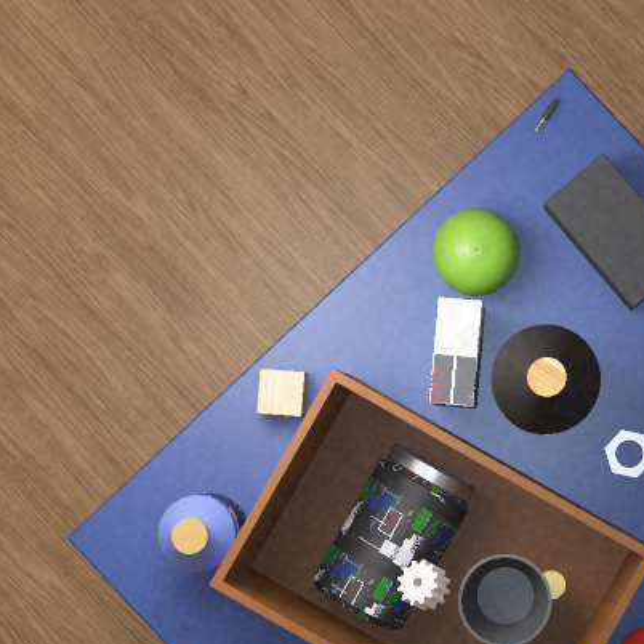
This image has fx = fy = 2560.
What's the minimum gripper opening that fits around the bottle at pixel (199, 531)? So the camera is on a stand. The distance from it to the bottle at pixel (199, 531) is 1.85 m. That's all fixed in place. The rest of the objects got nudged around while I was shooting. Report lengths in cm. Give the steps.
Depth ≈ 185.0 cm (from the question)
Opposite edges: (167, 511), (229, 547)
Span in pixels = √((229 - 167)² + (547 - 511)²) = 72 px
Actual span = depth · span in pixels / focal length = 185.0 · 72 / 2560 = 5.2 cm
